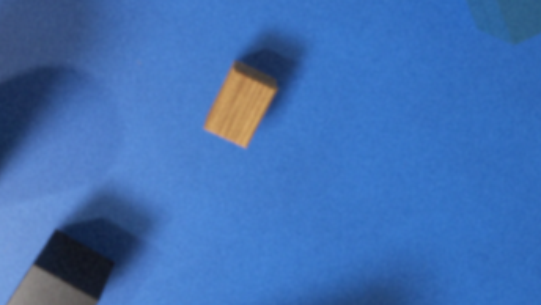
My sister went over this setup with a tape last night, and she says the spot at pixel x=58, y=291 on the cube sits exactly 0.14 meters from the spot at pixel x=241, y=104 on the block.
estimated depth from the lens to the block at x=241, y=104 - 0.32 meters
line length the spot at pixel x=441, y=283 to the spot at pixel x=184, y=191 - 0.165 meters
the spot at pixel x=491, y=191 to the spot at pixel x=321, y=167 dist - 0.1 meters
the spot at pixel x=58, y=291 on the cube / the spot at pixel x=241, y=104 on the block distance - 0.14 meters
